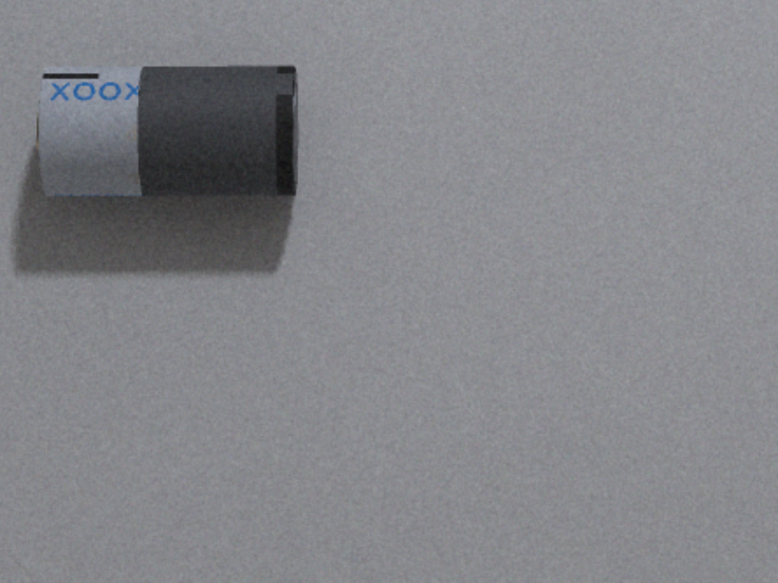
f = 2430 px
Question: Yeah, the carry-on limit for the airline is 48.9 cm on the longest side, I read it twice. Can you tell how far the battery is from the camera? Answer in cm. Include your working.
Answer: Physical size: about 5.0 cm
Opposite edges: (37, 131), (297, 131)
Size in the image = 297 - 37 = 260 px
Distance from the camera = focal length * physical size / size in the image = 2430 * 5.0 / 260 = 46.7 cm
